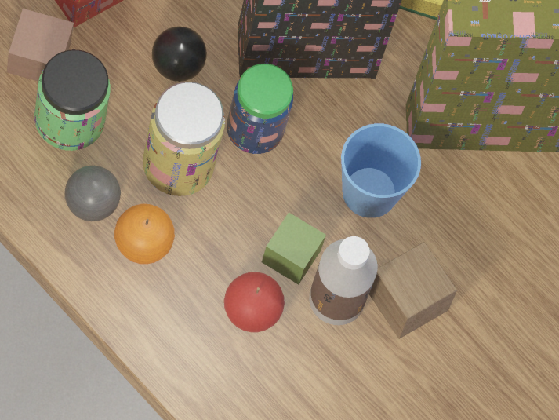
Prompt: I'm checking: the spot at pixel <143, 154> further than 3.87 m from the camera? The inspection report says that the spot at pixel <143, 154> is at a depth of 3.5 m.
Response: nope

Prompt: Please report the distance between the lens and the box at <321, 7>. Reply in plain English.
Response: The depth is 3.4 m.

